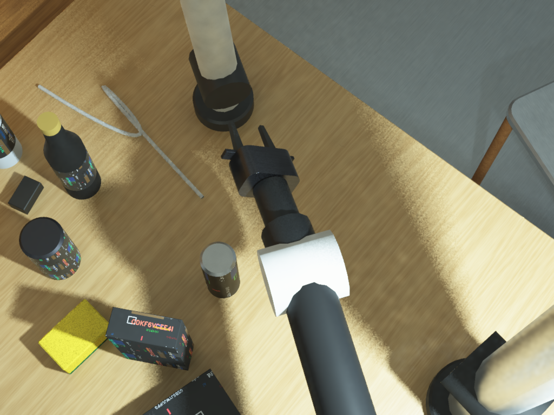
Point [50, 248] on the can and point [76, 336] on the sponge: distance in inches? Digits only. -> 5.6
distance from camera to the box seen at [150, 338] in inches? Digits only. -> 45.2
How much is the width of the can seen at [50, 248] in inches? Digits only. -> 2.5
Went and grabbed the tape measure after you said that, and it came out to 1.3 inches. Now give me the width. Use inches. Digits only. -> 1.3
